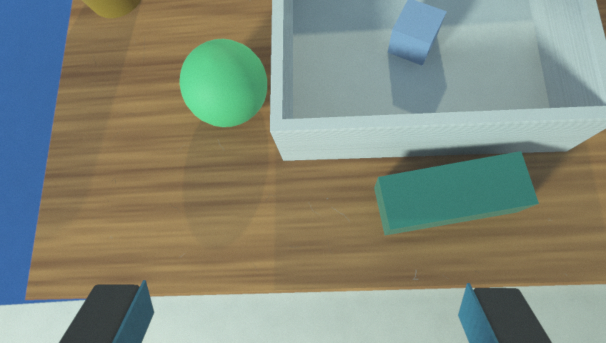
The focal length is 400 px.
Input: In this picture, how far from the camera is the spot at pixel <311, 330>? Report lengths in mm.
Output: 901 mm
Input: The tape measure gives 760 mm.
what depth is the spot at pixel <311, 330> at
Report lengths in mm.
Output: 760 mm
